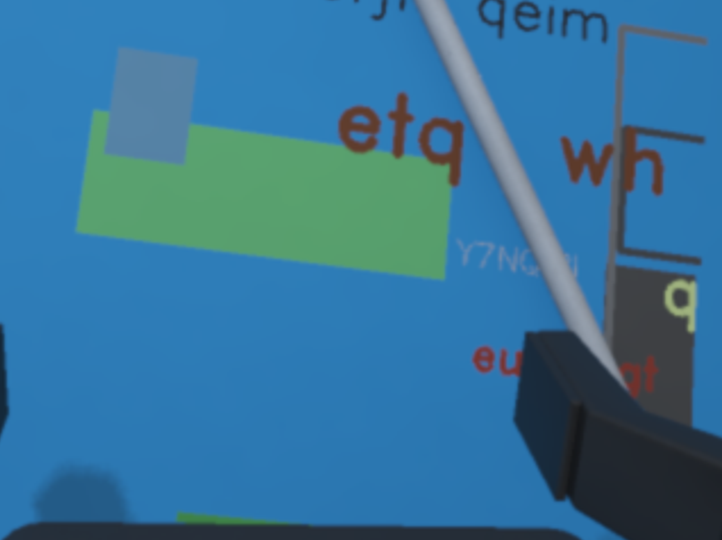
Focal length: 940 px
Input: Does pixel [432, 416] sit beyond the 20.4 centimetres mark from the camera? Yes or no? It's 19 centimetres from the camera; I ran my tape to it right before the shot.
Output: No
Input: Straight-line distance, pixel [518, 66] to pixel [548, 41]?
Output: 0.9 centimetres
